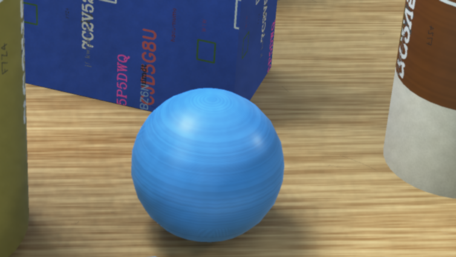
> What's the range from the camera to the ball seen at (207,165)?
Around 490 mm
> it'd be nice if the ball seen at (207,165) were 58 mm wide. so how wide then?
Around 55 mm
